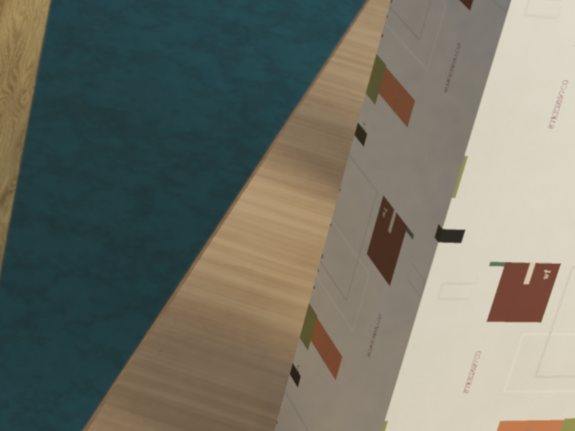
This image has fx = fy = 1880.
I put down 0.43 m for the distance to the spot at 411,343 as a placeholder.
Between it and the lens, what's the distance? Around 0.544 m.
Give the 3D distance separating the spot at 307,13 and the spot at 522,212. Around 2.858 m.
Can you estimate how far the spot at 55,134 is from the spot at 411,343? Around 2.198 m.
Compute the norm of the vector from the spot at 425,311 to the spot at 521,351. Around 0.039 m.
